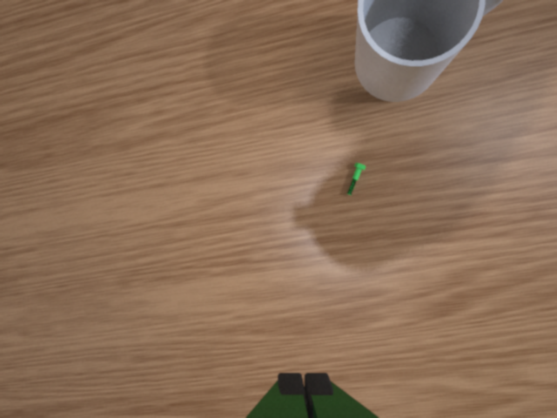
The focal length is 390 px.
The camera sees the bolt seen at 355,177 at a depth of 0.324 meters.
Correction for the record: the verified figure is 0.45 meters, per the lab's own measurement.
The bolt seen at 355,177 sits 0.45 meters from the camera.
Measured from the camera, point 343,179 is 0.461 meters away.
